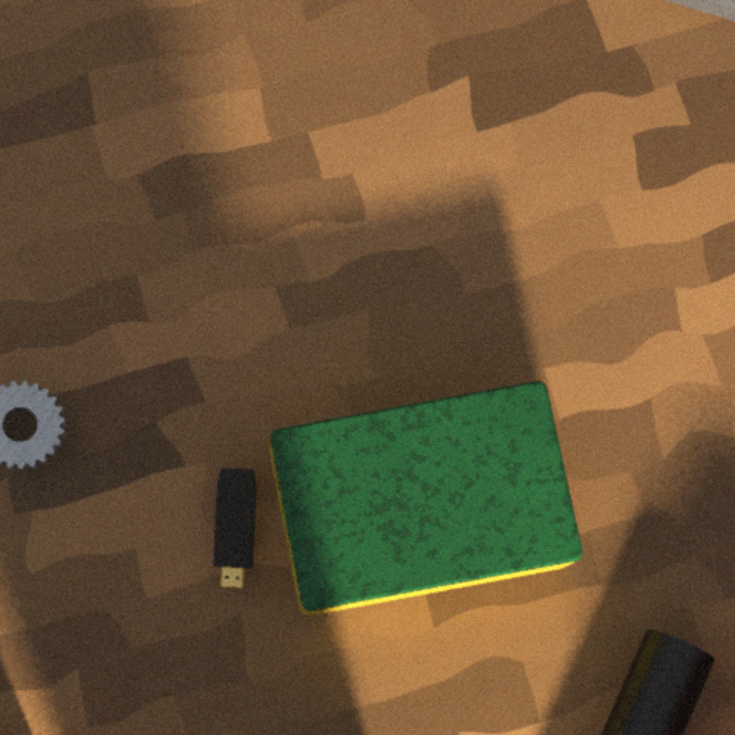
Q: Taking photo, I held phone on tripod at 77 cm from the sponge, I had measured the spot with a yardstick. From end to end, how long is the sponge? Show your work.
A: Depth = 77.0 cm (your figure)
Endpoints: (284, 523), (564, 471)
Size in the image = √((564 - 284)² + (523 - 471)²) = 285 px
Focal length ≈ 1900 px
Actual size = depth · size in the image / focal length = 77.0 · 285 / 1900 = 11.6 cm
